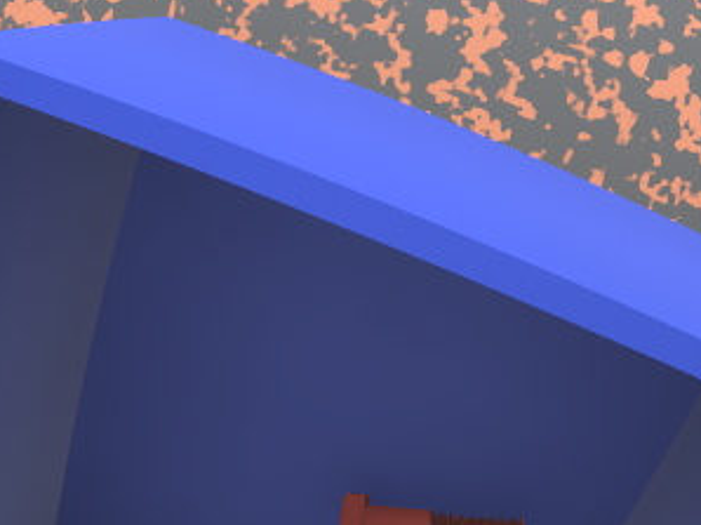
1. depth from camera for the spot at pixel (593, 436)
I'd say 14.6 centimeters.
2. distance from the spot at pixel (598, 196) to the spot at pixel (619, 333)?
Roughly 5.3 centimeters in a straight line.
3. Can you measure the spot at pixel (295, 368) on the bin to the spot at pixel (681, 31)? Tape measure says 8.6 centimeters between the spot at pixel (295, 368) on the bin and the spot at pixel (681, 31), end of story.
I get 8.6 centimeters.
